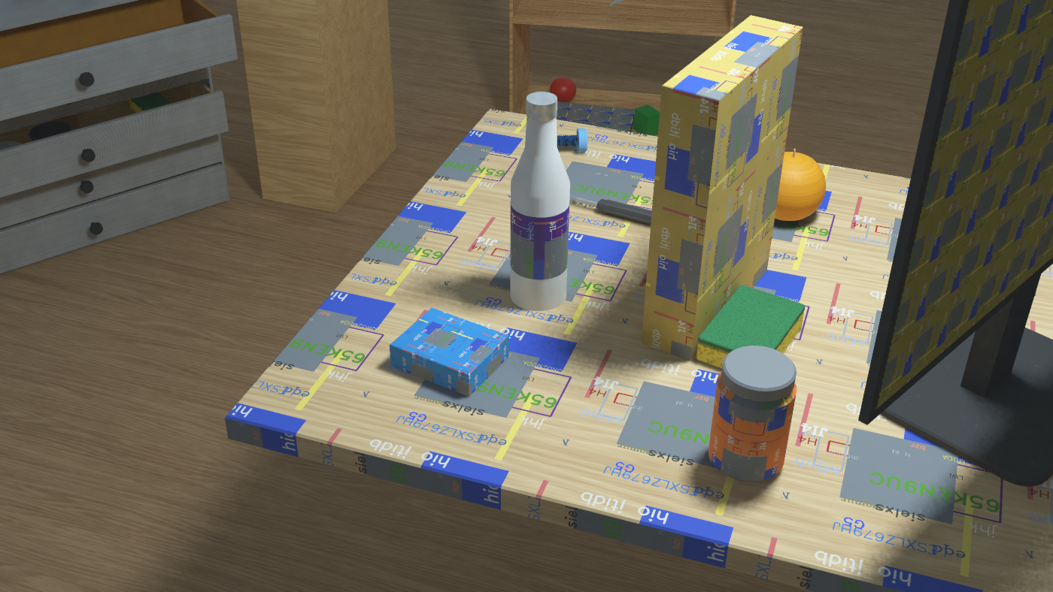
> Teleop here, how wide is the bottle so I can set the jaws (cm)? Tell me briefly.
roughly 5.8 cm
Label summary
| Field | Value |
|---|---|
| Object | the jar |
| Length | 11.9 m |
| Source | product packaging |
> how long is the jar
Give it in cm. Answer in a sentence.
It looks closer to 11.9 cm, so I'd double-check that 11.9 m.
